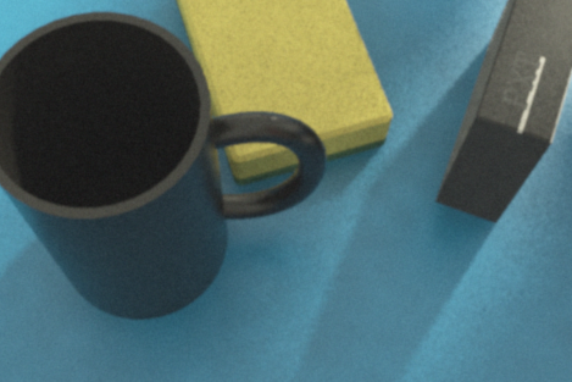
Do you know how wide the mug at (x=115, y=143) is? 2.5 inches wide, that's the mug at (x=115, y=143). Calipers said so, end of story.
2.5 inches
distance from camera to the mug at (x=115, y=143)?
11.7 inches
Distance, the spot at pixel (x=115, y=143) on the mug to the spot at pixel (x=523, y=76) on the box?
5.5 inches
